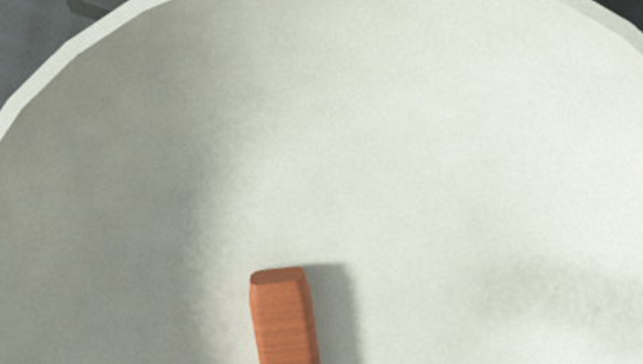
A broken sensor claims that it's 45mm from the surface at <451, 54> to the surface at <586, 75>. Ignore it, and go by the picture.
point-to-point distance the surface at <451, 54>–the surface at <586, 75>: 30mm
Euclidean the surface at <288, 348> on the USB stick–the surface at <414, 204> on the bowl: 51mm
